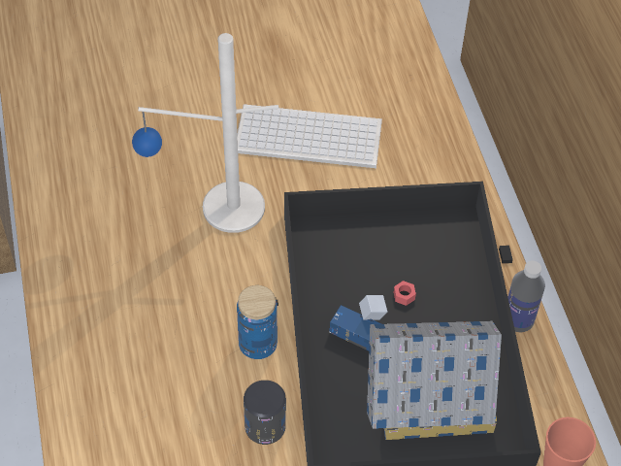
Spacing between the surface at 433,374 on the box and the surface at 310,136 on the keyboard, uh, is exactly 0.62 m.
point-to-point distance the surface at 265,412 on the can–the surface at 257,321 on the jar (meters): 0.15
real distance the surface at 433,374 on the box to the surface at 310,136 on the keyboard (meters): 0.62
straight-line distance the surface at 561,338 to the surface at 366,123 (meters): 0.74
